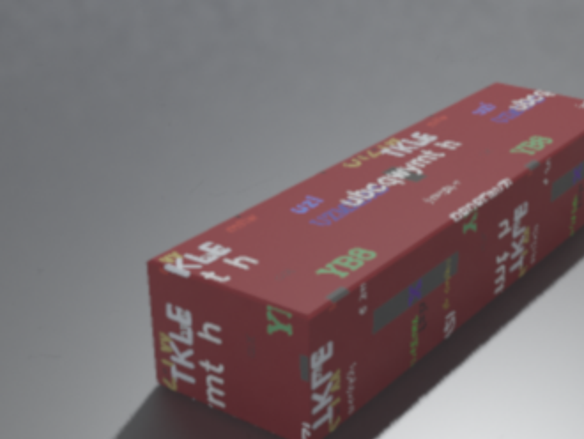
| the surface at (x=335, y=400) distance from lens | 0.258m |
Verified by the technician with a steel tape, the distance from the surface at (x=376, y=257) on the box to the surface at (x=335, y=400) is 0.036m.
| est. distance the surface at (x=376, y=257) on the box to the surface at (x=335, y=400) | 0.036m |
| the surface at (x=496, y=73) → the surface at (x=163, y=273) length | 0.303m |
